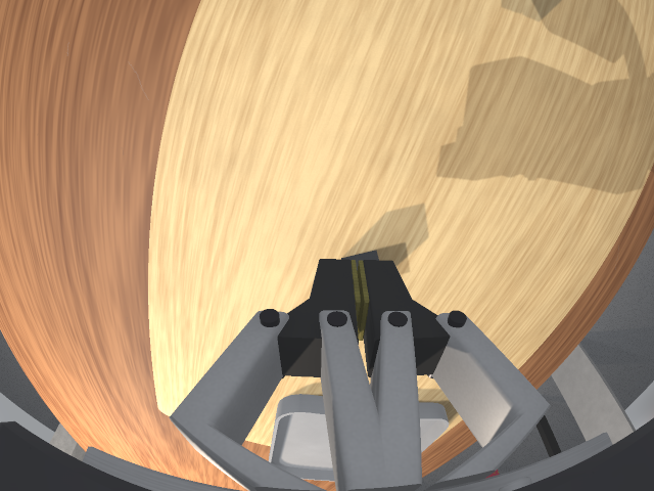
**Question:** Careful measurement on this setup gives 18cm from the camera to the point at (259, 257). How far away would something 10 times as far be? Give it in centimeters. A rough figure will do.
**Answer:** 180

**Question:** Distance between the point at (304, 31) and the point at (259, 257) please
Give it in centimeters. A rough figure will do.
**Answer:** 13

